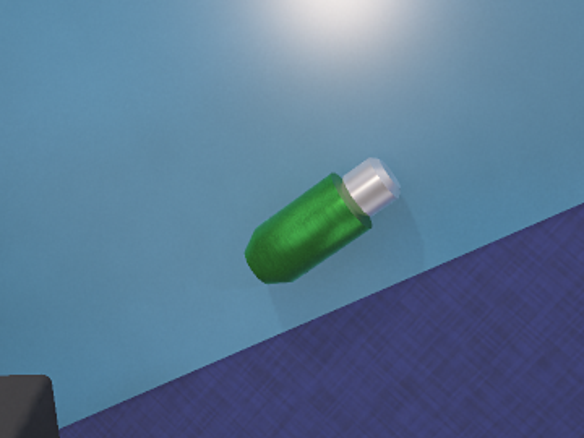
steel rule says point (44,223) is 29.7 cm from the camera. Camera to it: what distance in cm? From what you told me, 29.7 centimetres.
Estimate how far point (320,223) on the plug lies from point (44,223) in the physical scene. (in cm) I get 12.5 centimetres.
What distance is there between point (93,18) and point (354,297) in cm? I get 14.9 centimetres.
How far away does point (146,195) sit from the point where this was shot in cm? 28.4 centimetres from the camera.
